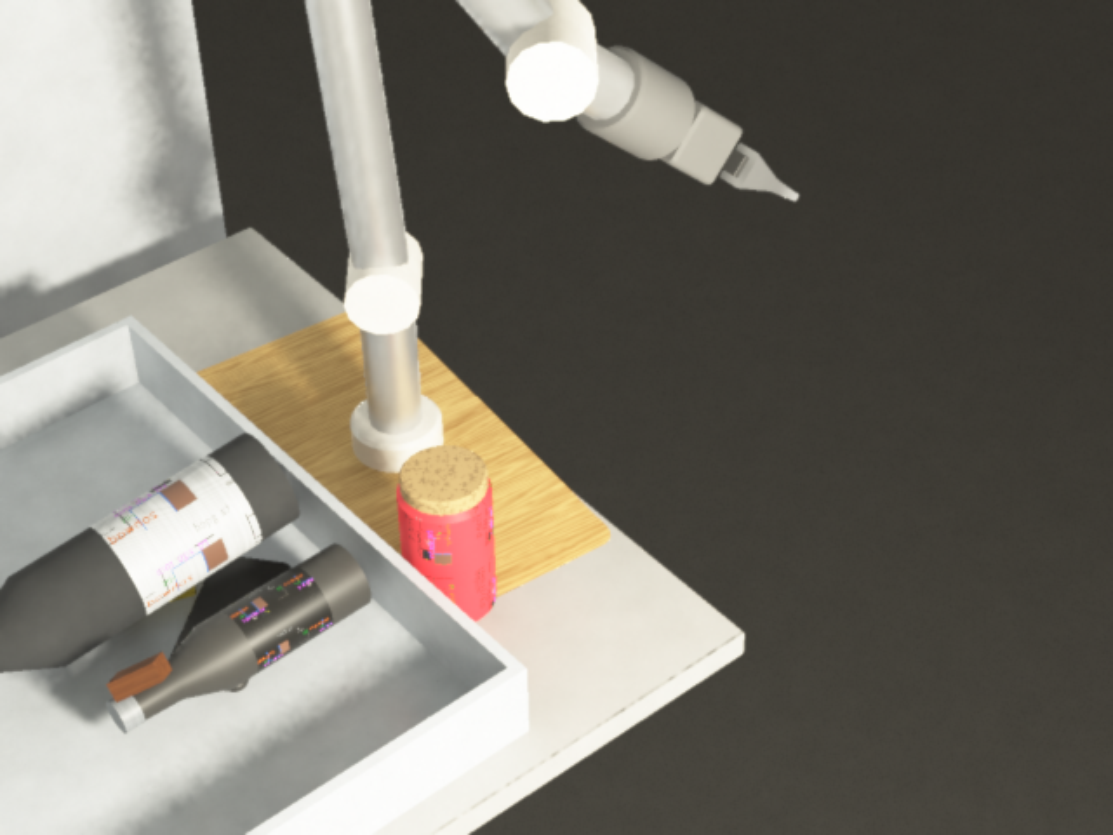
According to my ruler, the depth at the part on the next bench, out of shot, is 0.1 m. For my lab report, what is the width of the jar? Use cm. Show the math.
Distance from the camera ≈ 163.8 cm
Edges: (400, 535), (492, 531)
Size in the image = √((492 - 400)² + (535 - 531)²) = 92 px
Focal length ≈ 1970 px
Physical size = distance from the camera · size in the image / focal length = 163.8 · 92 / 1970 = 7.6 cm
